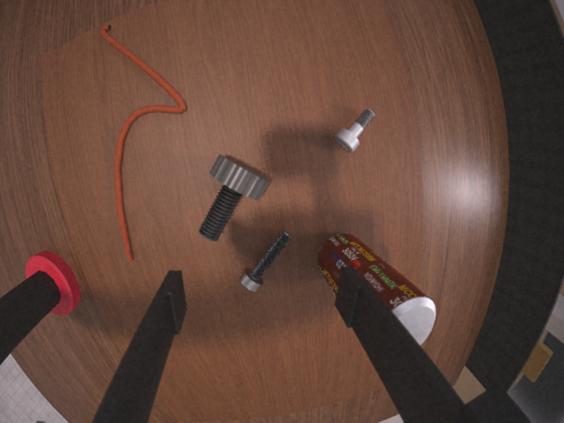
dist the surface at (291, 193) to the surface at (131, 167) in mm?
159 millimeters
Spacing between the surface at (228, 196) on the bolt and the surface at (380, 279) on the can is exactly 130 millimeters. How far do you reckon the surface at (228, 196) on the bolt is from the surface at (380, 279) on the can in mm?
130 millimeters
